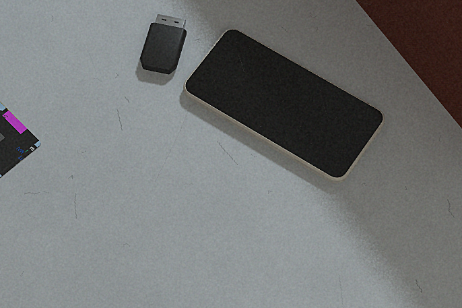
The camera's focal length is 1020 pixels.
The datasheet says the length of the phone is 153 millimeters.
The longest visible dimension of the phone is 153 millimeters.
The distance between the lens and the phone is 809 millimeters.
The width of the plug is 30 millimeters.
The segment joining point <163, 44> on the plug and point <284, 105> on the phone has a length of 112 millimeters.
